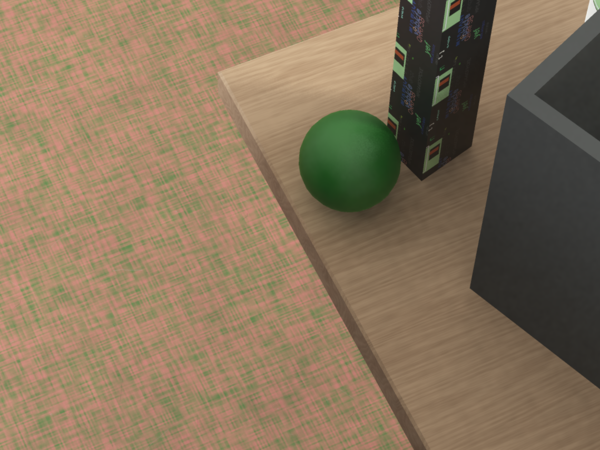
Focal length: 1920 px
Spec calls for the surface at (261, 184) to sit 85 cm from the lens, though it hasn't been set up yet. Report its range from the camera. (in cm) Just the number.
222.3
